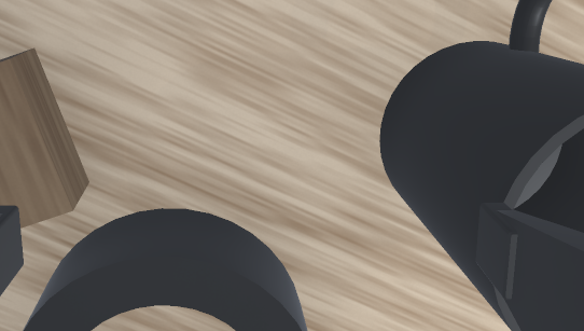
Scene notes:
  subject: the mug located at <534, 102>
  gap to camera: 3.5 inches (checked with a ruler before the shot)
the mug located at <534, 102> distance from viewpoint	3.5 inches.
